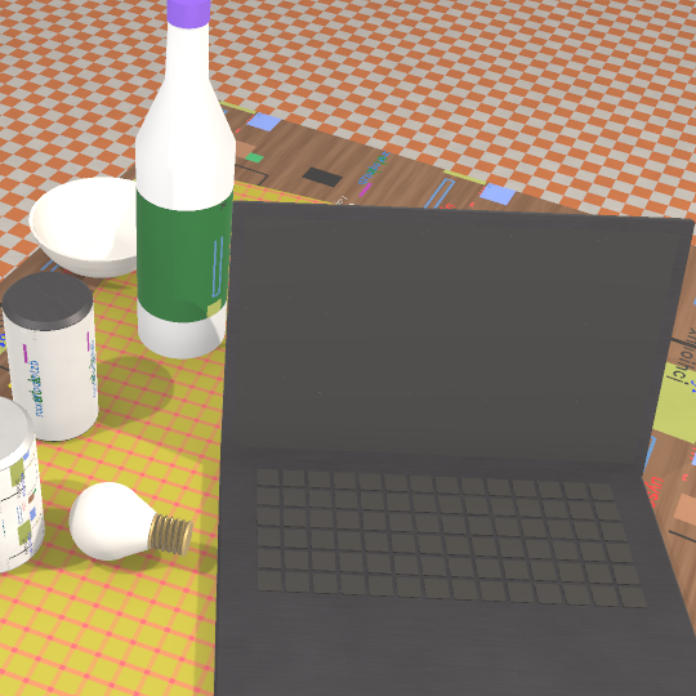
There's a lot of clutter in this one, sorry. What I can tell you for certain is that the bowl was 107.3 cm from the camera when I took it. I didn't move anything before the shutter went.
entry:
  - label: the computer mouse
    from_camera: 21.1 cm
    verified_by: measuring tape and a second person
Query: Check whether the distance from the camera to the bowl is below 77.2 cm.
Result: no
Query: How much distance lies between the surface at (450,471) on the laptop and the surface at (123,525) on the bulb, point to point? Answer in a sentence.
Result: I get 25.8 cm.
